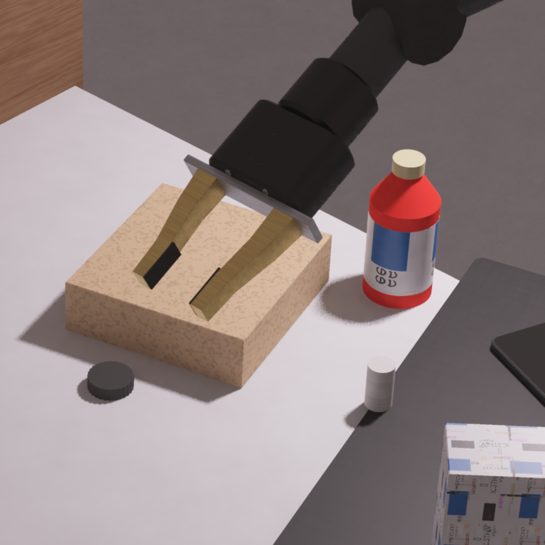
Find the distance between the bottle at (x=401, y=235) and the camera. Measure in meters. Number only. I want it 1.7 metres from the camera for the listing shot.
2.12

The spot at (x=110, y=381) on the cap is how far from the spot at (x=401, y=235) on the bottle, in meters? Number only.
0.3

